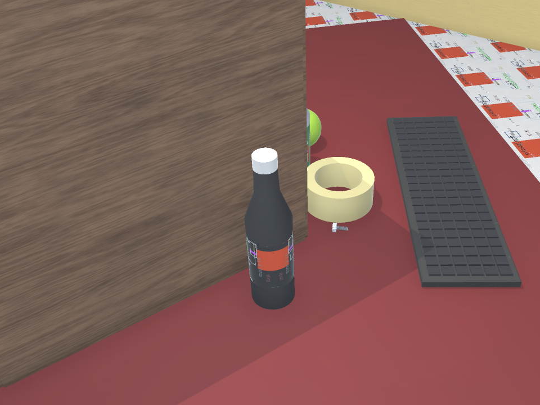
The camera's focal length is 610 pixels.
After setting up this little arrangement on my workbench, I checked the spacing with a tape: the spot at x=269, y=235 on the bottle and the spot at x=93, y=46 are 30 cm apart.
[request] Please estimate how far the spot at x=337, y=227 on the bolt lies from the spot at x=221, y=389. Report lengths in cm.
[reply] 32.2 cm
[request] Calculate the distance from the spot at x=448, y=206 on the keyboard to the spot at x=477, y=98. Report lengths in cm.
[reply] 200.6 cm
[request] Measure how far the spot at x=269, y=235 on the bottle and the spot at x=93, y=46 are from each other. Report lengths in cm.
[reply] 30 cm
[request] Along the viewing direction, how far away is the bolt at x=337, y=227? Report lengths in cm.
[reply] 93.3 cm
